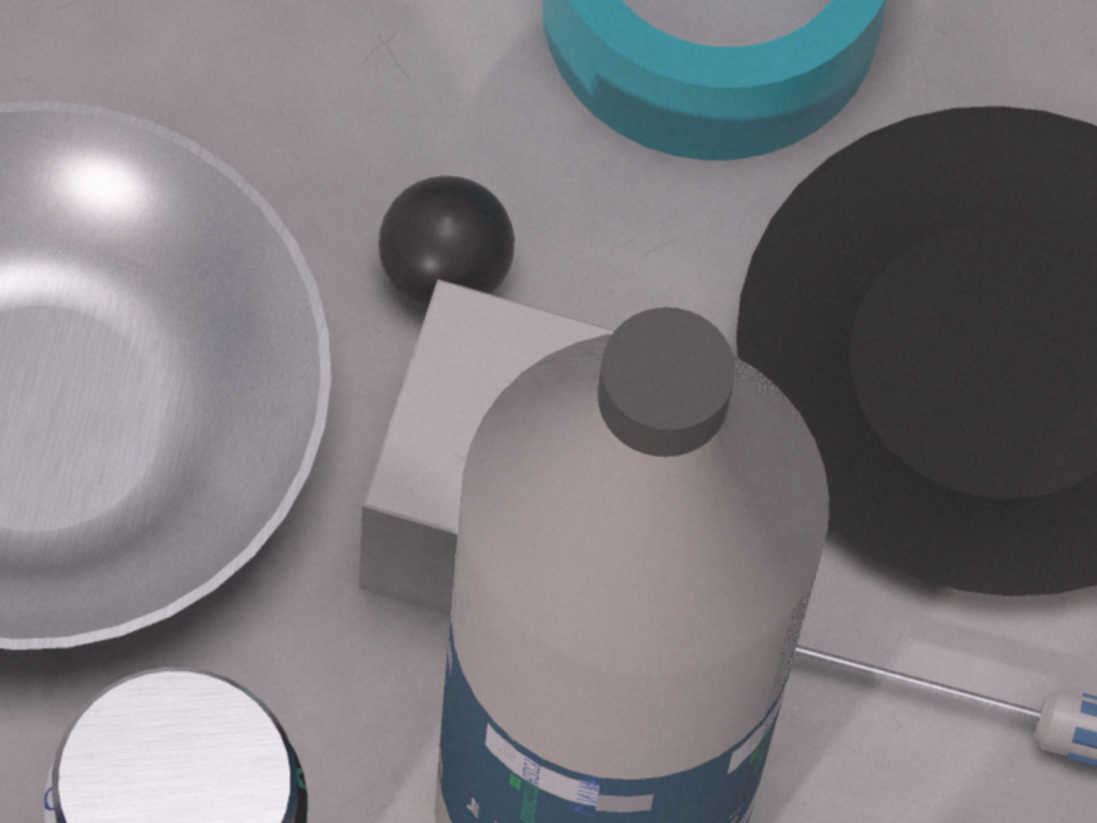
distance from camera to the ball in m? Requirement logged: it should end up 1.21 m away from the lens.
about 1.42 m
